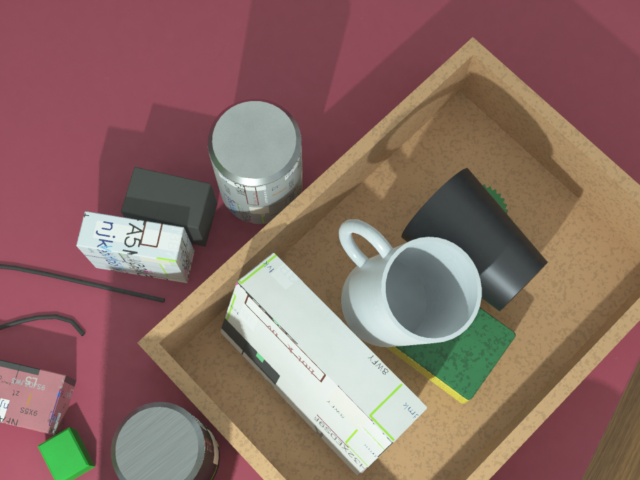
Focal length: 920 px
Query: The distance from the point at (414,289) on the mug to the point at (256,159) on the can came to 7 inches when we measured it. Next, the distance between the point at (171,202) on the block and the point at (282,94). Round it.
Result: approximately 7 inches
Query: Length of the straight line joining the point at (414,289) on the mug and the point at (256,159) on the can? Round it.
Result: 7 inches
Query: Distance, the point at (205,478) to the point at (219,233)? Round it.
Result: approximately 9 inches
